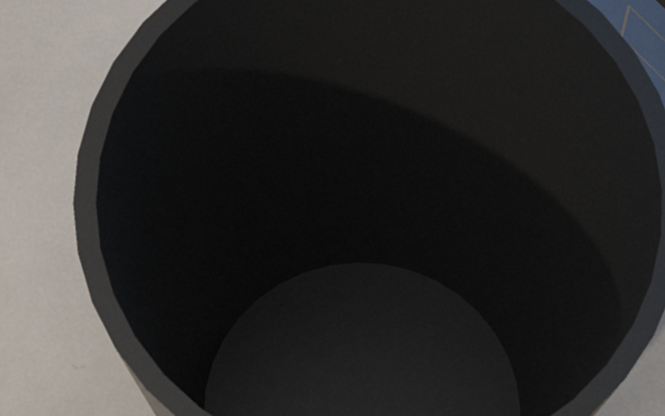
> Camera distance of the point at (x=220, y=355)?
About 50.4 cm.
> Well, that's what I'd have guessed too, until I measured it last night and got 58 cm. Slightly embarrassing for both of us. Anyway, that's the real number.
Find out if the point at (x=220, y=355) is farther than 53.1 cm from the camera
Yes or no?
Yes
